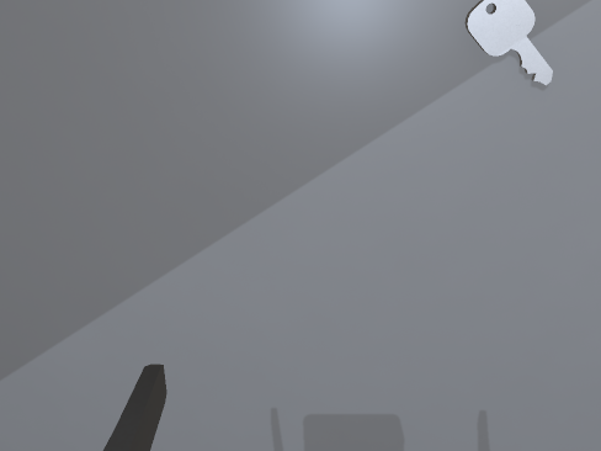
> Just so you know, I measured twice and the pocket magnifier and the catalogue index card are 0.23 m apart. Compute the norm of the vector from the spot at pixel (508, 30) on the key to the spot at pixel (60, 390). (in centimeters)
Approximately 28.7cm.
